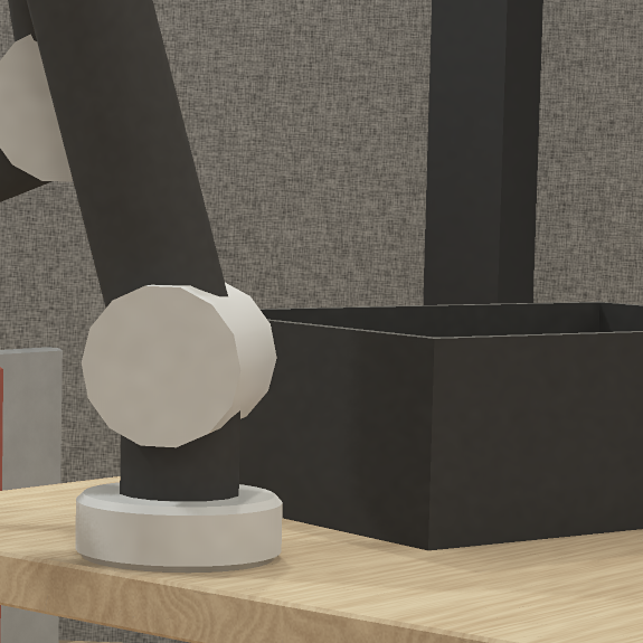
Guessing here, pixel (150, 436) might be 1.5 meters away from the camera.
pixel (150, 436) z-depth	1.23 meters
